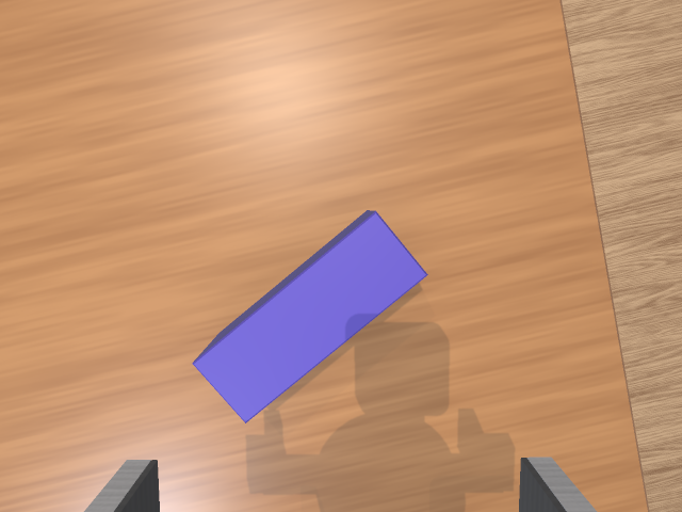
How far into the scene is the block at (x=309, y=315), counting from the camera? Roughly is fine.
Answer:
about 0.2 m
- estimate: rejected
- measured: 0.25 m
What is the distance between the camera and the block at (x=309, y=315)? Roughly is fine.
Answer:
0.25 m
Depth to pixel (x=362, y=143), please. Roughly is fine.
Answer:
about 0.3 m
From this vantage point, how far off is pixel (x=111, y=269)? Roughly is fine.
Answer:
about 0.31 m
